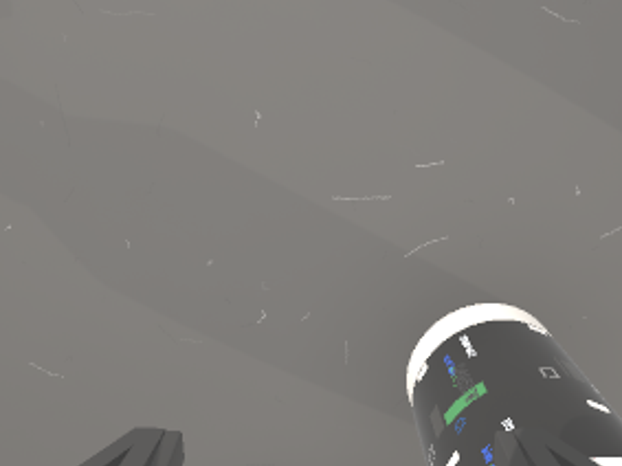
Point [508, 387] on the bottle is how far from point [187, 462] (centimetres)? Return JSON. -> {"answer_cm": 12}
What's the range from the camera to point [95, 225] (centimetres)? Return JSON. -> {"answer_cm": 21}
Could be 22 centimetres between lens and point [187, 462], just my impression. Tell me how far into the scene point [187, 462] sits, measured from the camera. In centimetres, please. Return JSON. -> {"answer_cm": 23}
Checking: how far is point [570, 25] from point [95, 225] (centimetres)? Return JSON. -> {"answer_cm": 16}
